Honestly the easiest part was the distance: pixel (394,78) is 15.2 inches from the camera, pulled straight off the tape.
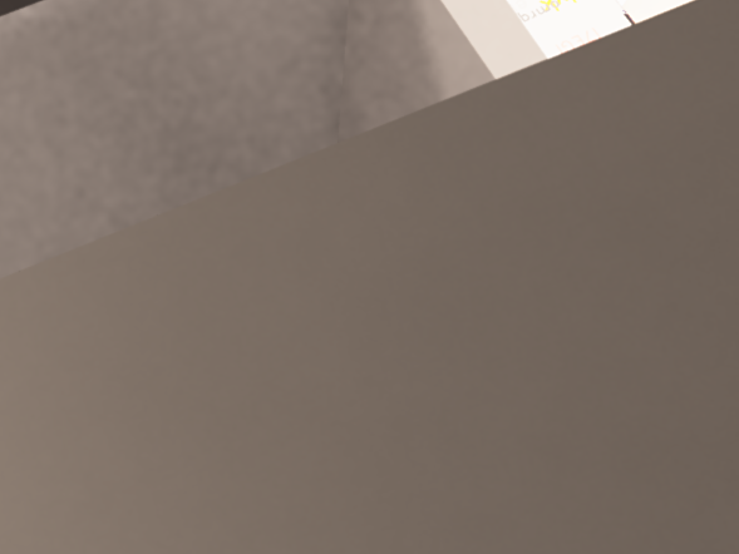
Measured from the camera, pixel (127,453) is 11.8 inches away.
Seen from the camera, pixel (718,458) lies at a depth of 11.9 inches.
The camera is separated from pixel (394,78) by 15.2 inches.
